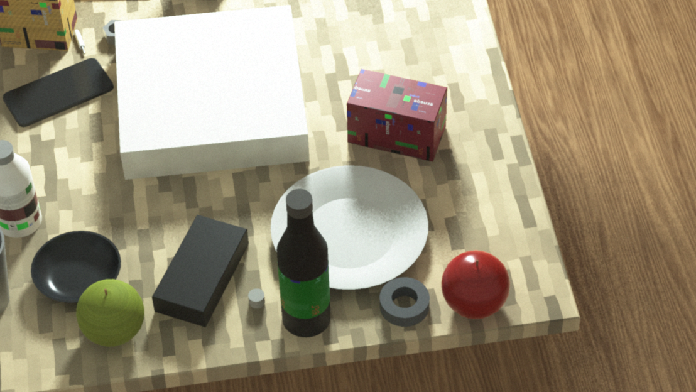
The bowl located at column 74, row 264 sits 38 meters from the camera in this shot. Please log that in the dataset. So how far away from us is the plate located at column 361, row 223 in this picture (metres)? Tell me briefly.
I'd say 2.18 meters.

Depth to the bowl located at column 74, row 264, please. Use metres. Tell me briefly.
Roughly 2.14 meters. The 38 meters figure must have the wrong number or unit.

